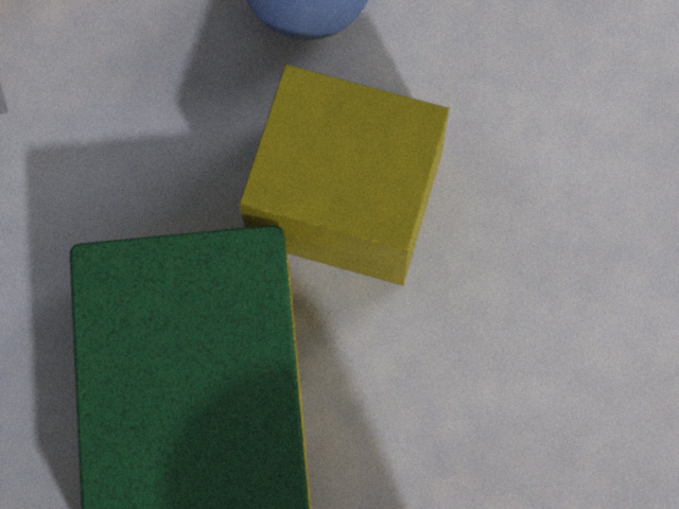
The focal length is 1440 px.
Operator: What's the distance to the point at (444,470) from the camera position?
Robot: 436 millimetres.
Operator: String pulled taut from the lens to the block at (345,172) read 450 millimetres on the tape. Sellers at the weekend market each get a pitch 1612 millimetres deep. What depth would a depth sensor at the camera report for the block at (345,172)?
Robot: 450 millimetres.
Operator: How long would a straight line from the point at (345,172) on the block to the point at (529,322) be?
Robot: 84 millimetres.
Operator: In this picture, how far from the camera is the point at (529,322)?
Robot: 480 millimetres.
